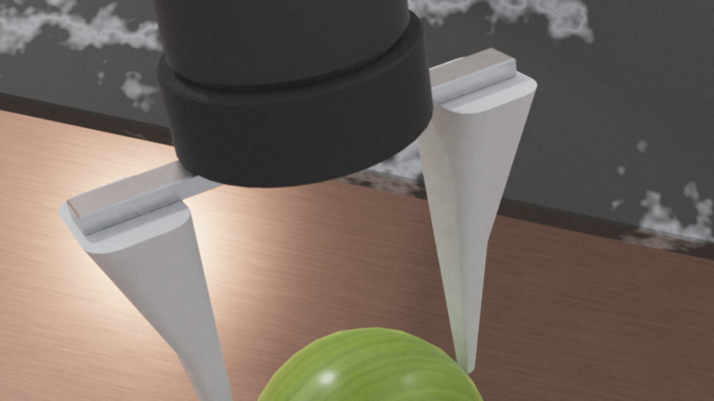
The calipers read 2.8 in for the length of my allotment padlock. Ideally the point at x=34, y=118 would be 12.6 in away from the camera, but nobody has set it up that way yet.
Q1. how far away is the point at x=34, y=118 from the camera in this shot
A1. 55.7 in.

